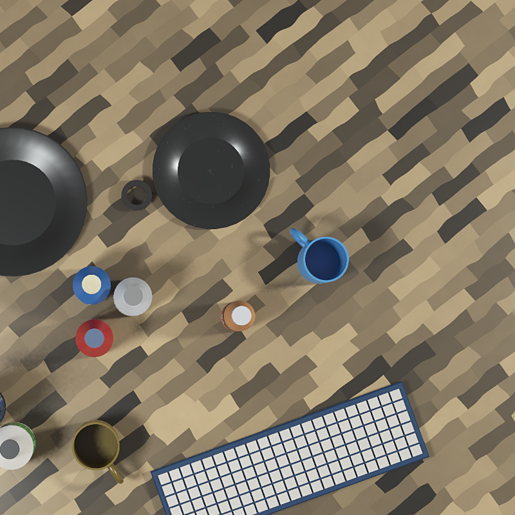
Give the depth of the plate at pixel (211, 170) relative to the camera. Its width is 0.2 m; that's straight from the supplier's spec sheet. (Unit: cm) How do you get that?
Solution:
True size ≈ 20.0 cm, as given
Edge pixels: (152, 170), (269, 170)
Size in the image = 269 - 152 = 117 px
Focal length ≈ 1860 px
Distance = focal length × true size / size in the image = 1860 × 20.0 / 117 = 317.9 cm
